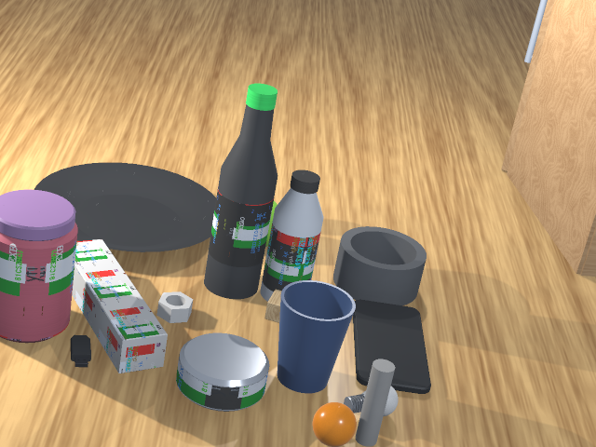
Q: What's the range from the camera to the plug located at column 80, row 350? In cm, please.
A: roughly 108.8 cm
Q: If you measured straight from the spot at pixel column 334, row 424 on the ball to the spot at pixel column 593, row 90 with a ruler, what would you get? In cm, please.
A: roughly 62.1 cm
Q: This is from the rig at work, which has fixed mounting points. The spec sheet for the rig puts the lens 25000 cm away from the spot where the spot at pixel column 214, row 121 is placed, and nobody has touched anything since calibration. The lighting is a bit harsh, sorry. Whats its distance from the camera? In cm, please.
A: That 25000 cm doesn't fit this picture. I'd estimate 165.6 cm.
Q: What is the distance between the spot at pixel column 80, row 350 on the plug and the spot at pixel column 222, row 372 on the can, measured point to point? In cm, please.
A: roughly 14.3 cm
